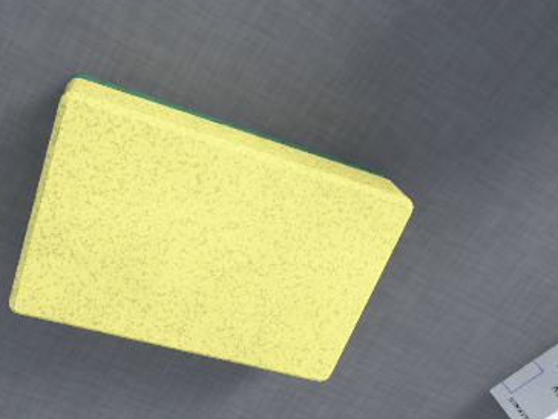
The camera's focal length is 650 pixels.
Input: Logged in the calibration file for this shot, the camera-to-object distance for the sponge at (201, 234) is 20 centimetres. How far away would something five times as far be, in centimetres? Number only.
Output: 100
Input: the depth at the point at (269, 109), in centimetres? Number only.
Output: 21.9
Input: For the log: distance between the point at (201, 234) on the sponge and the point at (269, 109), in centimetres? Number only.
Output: 4.9
